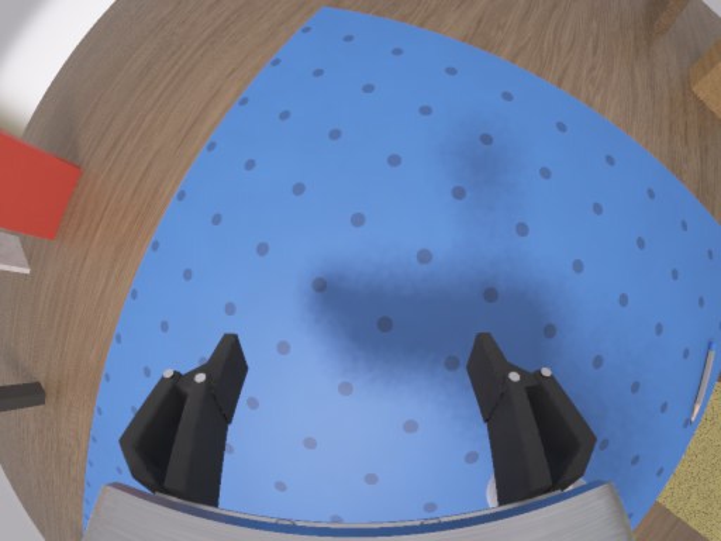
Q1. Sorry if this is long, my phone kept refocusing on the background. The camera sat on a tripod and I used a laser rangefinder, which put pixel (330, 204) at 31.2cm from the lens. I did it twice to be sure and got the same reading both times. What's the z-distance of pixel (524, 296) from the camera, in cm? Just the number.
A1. 27.2

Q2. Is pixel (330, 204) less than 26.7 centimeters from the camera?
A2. Nope

